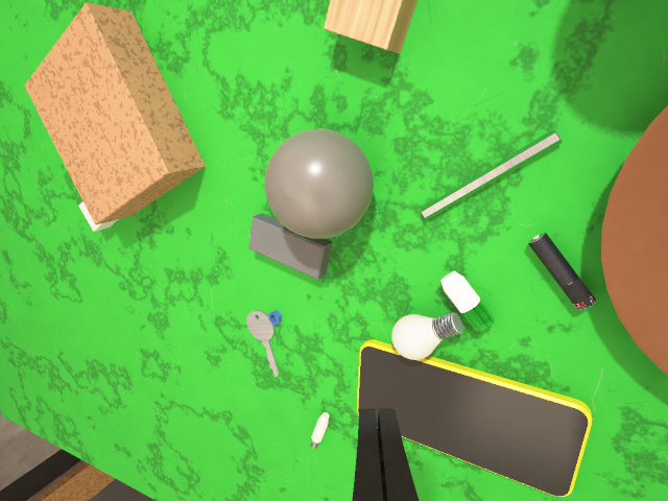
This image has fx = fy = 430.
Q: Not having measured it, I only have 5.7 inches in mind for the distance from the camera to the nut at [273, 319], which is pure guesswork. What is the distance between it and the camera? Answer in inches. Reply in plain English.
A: Along the camera's viewing axis, the nut at [273, 319] is 13.7 inches out.
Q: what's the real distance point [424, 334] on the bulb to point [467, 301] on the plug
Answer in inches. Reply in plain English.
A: Measured point to point, point [424, 334] on the bulb and point [467, 301] on the plug are 1.3 inches apart.
